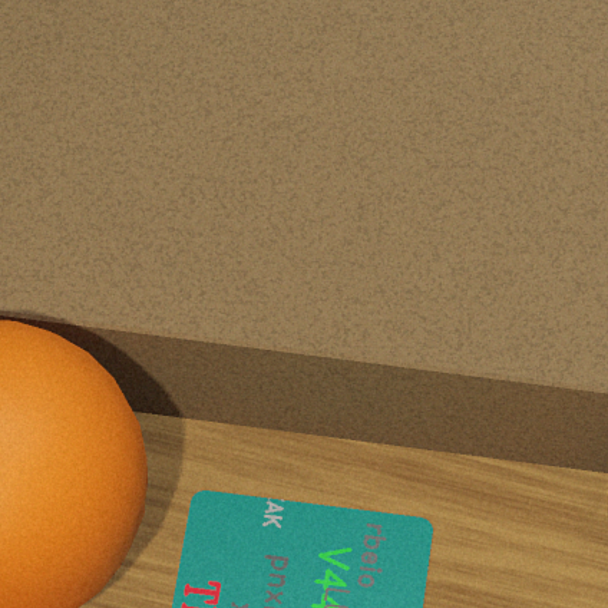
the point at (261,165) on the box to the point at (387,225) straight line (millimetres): 32
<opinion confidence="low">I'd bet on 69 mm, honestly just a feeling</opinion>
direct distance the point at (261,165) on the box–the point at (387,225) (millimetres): 32
